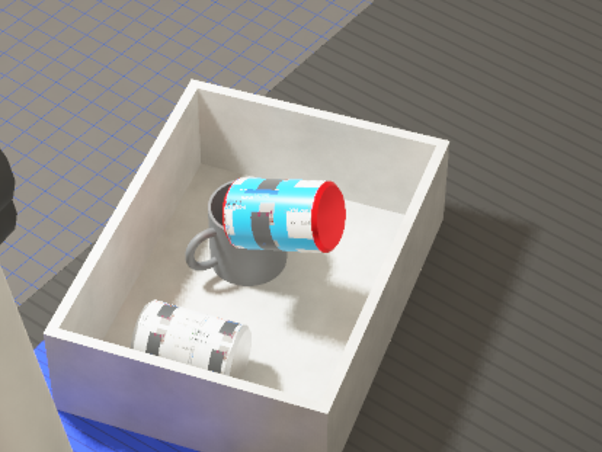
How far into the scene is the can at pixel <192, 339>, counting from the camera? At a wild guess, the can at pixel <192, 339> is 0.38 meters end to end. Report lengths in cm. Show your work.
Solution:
Real span ~ 12.1 cm
Endpoints: (137, 322), (249, 353)
Span in the image = sqrt((249 - 137)**2 + (353 - 322)**2) = 116 px
Focal length ~ 1960 px
Depth = focal length * real span / span in the image = 1960 * 12.1 / 116 = 204.4 cm
